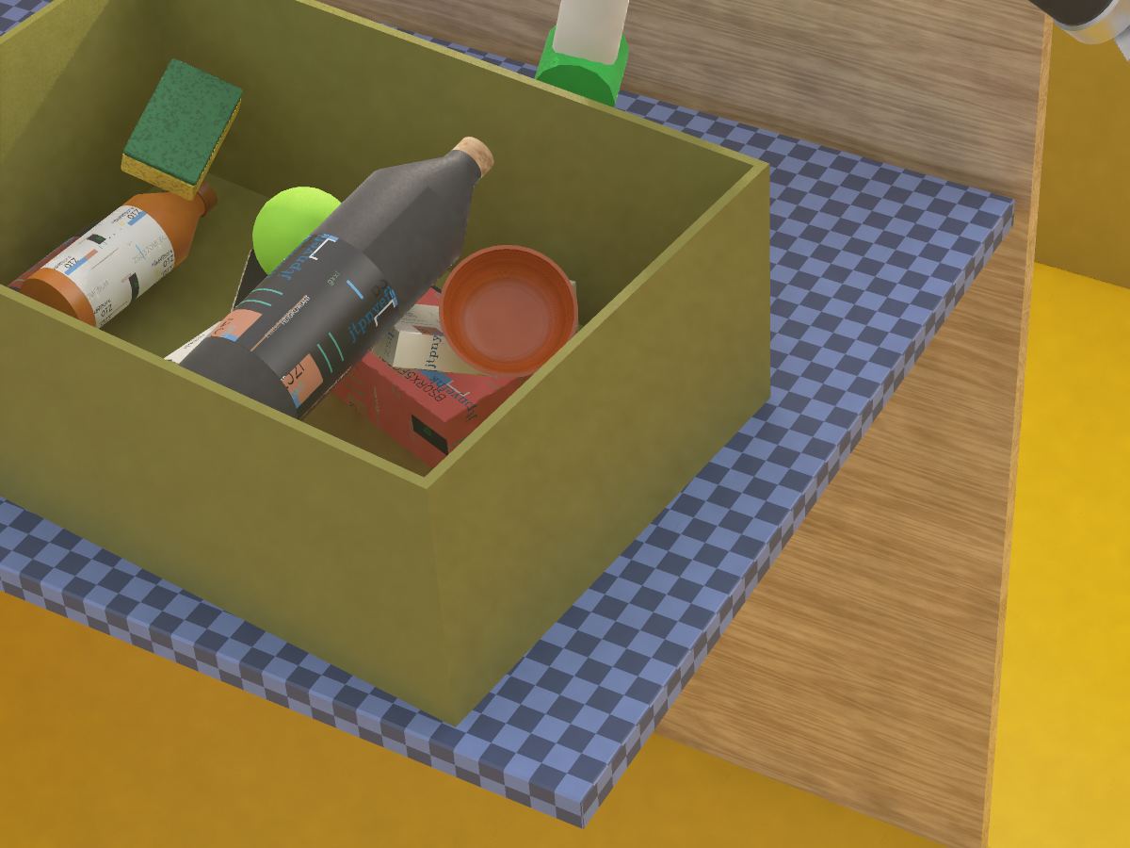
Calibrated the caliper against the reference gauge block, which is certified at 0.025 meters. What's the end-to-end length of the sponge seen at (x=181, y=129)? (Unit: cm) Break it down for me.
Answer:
Distance from the camera ≈ 211.2 cm
Opposite edges: (153, 184), (209, 74)
Size in the image = √((209 − 153)² + (184 − 74)²) = 123 px
Focal length ≈ 2650 px
Actual size = distance from the camera × size in the image / focal length = 211.2 × 123 / 2650 = 9.8 cm
